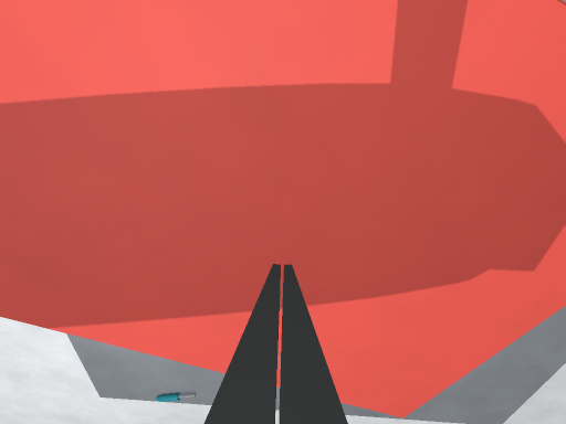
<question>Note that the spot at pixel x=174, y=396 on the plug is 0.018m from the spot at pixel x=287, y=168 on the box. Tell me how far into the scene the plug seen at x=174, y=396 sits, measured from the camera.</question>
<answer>That's 0.321m.</answer>
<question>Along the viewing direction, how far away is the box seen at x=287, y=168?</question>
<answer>Maybe 0.114m.</answer>
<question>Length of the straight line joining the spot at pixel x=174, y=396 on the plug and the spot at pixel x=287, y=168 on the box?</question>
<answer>That 0.018m doesn't fit this picture. I'd estimate 0.312m.</answer>
